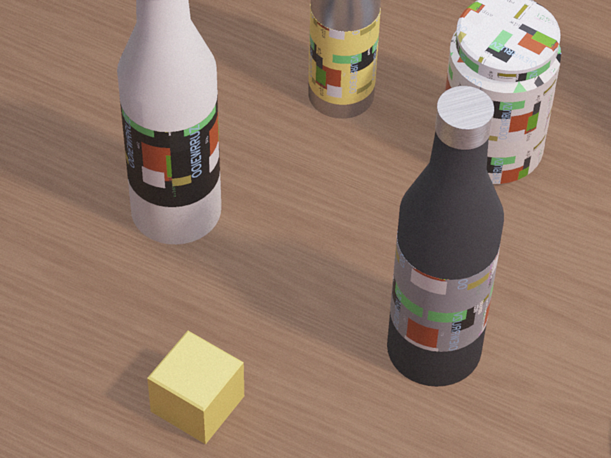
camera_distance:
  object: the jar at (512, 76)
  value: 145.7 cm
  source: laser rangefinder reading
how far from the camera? 145.7 cm
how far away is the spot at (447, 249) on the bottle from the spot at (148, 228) 31.6 cm
